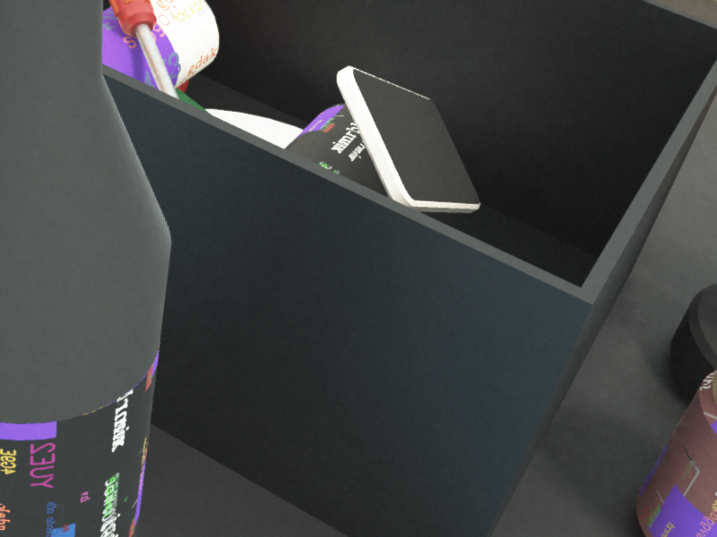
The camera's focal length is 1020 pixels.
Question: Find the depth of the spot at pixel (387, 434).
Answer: 0.412 m

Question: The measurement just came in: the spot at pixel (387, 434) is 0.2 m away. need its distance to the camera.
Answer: 0.2 m

